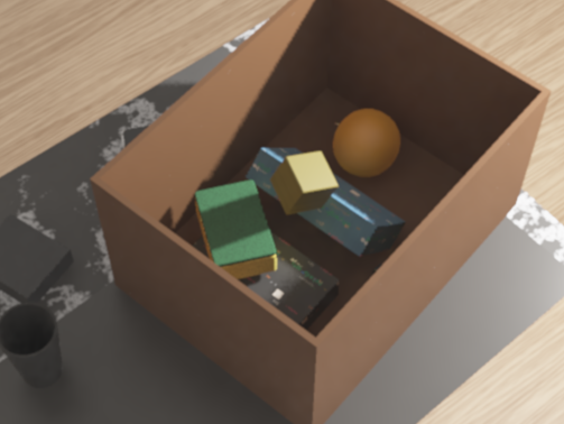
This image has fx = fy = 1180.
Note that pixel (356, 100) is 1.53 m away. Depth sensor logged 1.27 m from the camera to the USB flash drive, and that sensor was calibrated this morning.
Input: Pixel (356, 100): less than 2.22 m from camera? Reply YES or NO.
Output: YES
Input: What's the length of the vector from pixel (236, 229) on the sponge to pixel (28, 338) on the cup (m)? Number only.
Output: 0.26
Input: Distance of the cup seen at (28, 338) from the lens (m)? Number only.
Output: 1.31
